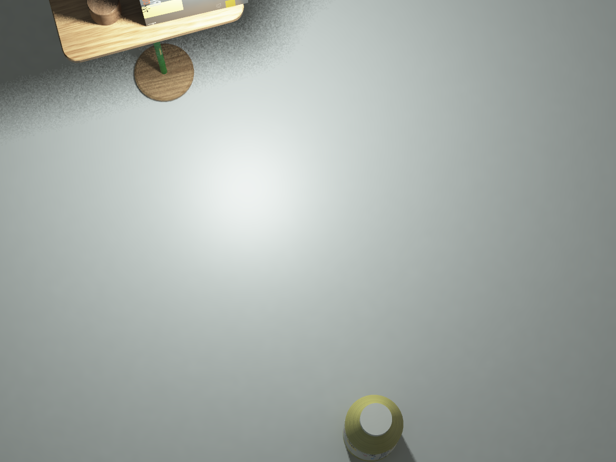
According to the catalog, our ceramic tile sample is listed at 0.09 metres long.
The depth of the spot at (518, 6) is 1.87 metres.
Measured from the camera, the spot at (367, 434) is 1.65 metres away.
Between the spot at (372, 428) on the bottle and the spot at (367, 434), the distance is 0.02 metres.
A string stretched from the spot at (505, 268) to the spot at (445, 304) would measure 0.07 metres.
